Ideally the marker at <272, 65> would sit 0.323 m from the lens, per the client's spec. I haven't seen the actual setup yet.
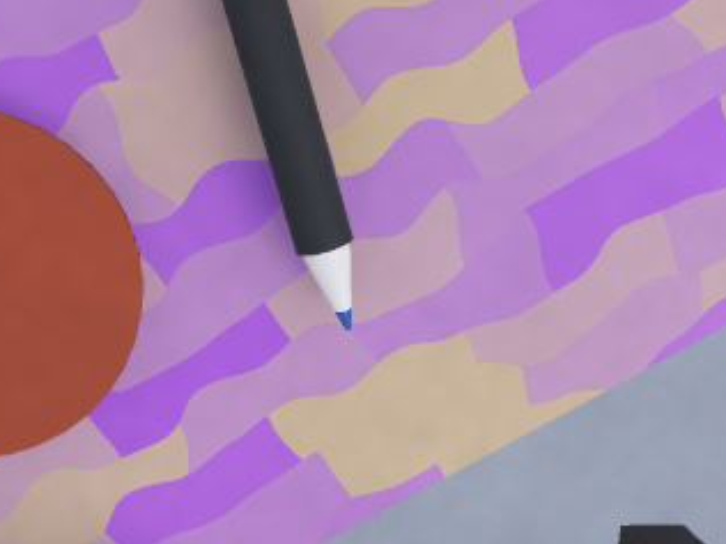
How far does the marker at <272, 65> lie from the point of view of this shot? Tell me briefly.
Roughly 0.224 m.

